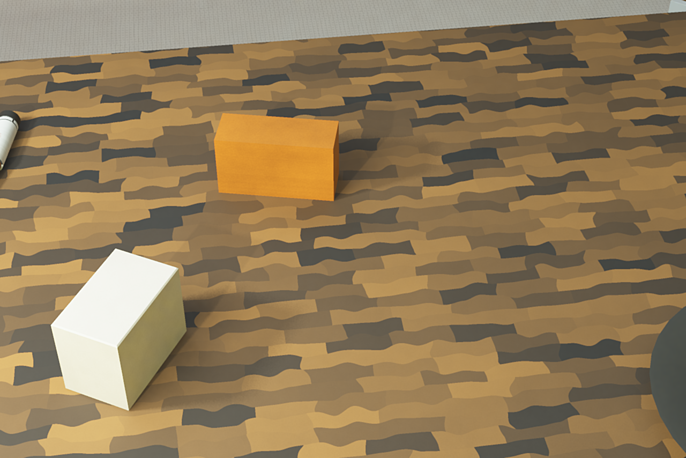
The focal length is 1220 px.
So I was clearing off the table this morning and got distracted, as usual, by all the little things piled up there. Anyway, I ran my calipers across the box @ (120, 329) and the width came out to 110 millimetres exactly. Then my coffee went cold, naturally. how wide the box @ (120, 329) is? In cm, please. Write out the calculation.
Physical span = 11.0 cm (given)
Answer: 11.0 cm
